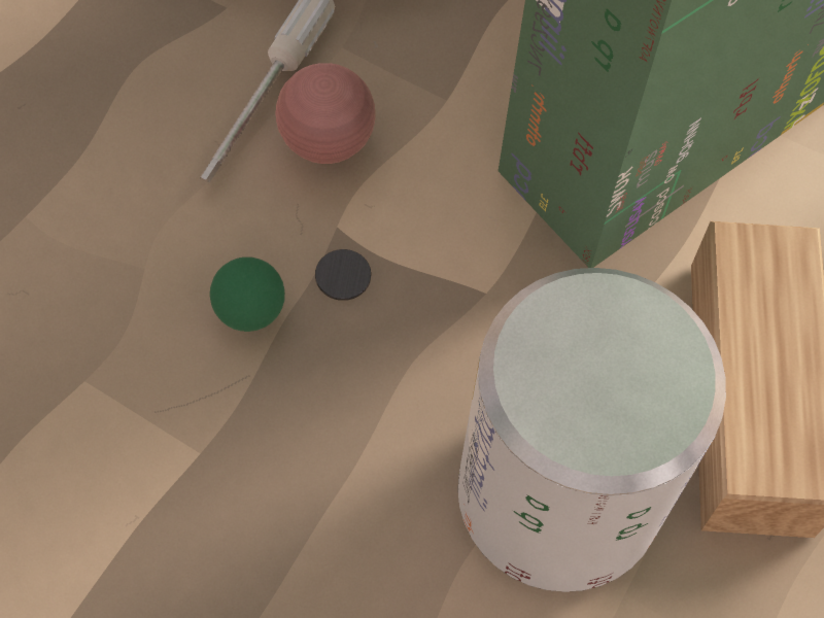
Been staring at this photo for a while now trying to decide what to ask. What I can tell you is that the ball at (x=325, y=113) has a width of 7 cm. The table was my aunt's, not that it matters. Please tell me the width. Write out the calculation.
Actual size = 7.0 cm, as given
There's nothing to calculate: the width is 7.0 cm.
